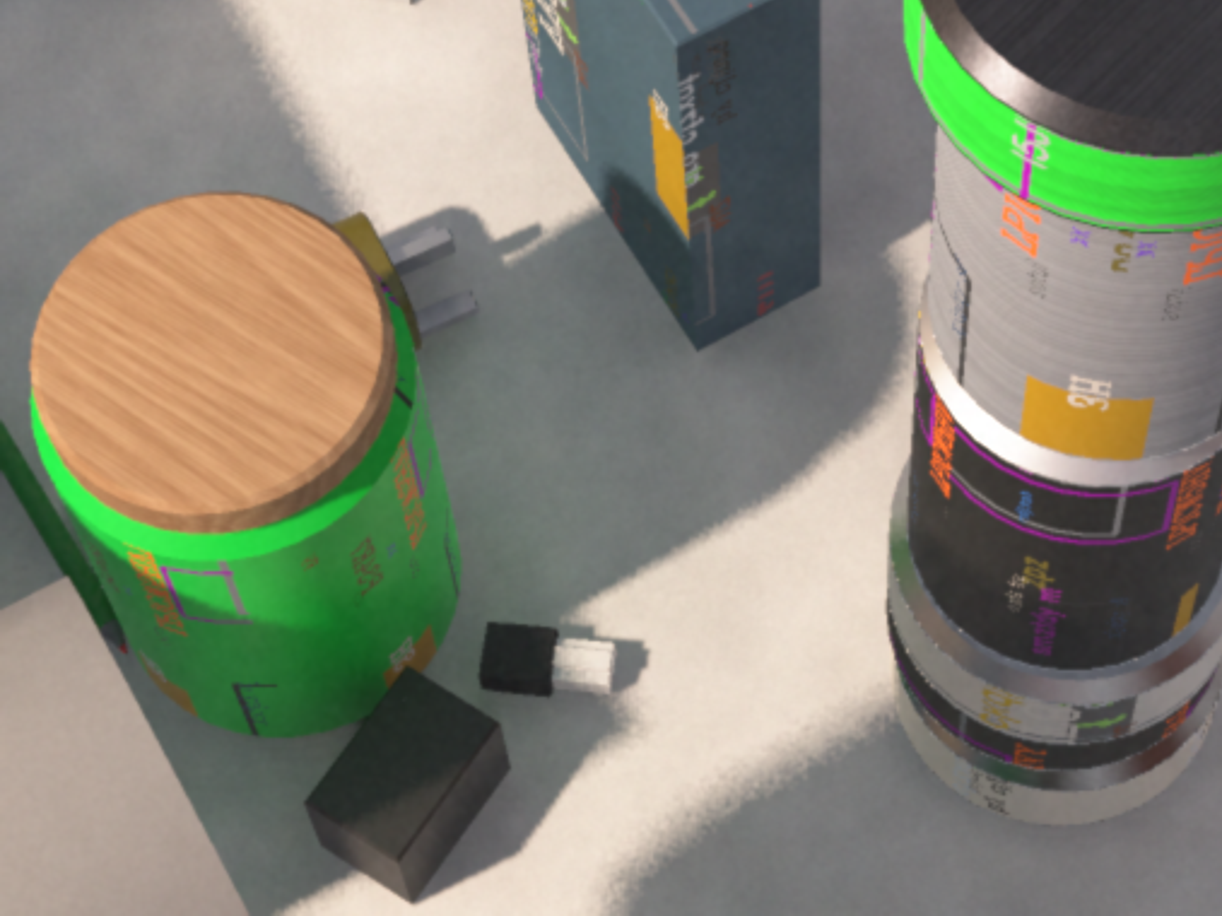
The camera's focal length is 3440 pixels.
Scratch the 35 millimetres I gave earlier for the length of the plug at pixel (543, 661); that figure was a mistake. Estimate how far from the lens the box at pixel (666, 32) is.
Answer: 801 millimetres
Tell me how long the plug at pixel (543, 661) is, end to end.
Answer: 34 millimetres
